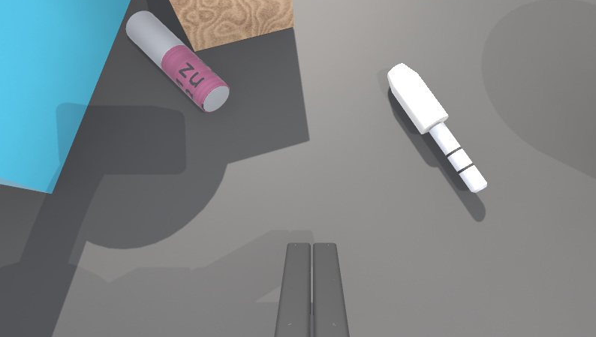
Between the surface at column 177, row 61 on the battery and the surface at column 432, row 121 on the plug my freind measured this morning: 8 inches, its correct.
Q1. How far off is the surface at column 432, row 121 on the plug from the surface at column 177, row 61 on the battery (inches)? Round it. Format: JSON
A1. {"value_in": 8}

